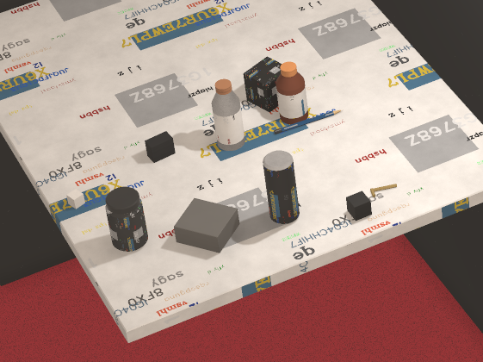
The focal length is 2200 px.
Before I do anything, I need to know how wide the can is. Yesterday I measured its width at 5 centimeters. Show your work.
Actual size = 5.0 cm (given)
No estimate is needed, so the answer is 5.0 cm.
